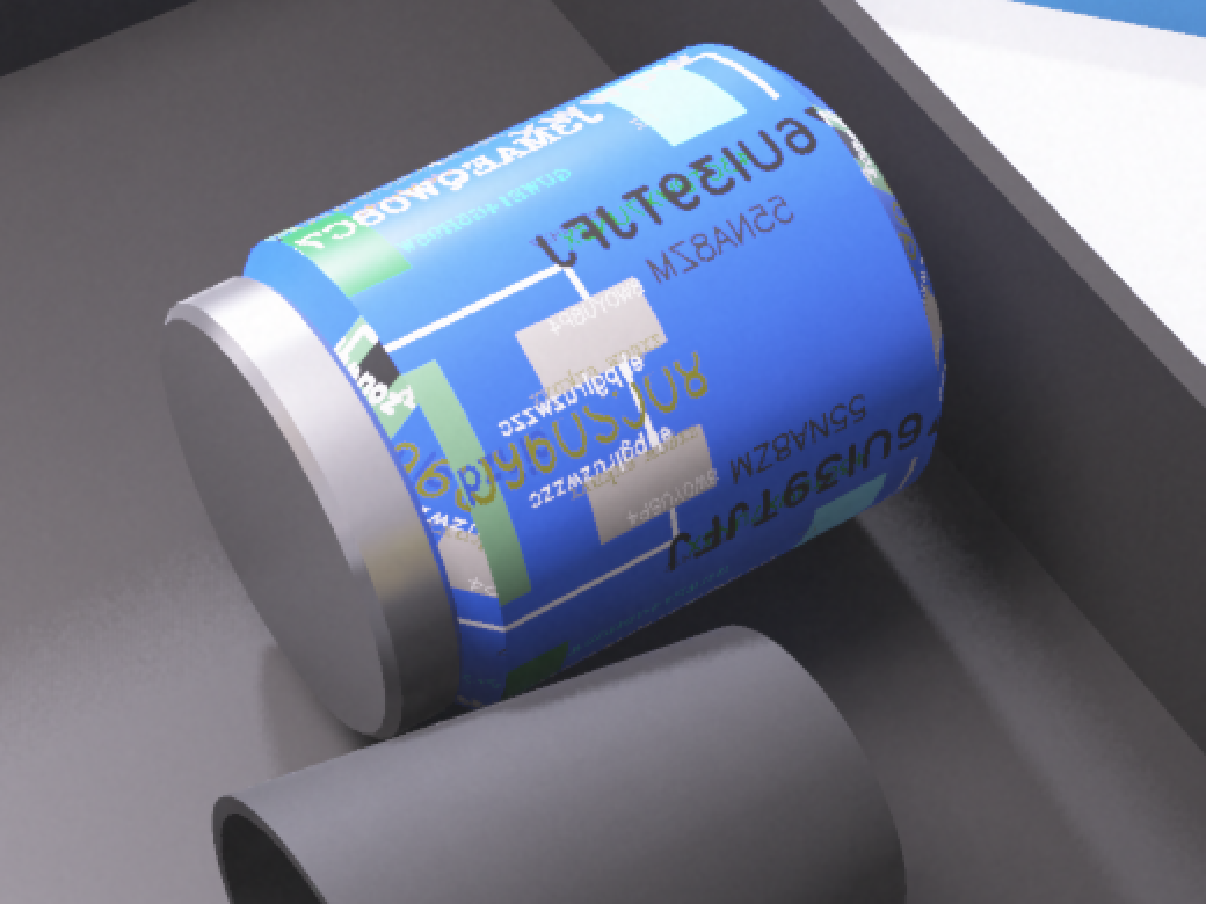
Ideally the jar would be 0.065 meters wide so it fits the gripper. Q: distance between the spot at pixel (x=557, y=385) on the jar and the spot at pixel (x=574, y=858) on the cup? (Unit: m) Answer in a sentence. From the spot at pixel (x=557, y=385) on the jar to the spot at pixel (x=574, y=858) on the cup it is 0.08 meters.
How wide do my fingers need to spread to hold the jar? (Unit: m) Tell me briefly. The jar has a width of 0.086 meters.
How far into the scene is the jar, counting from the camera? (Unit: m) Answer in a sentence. Along the camera's viewing axis, the jar is 0.427 meters out.
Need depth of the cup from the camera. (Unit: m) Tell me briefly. The depth at the cup is 0.388 meters.
